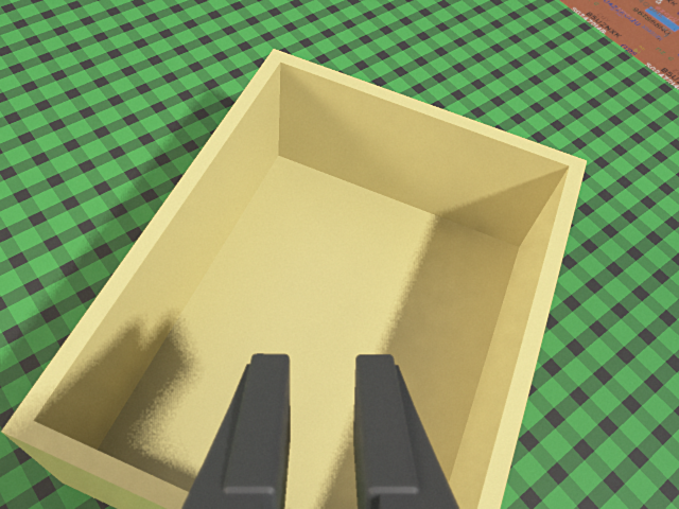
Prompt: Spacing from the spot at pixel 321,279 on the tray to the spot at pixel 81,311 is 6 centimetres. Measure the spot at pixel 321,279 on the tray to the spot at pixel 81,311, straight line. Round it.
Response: 6 centimetres

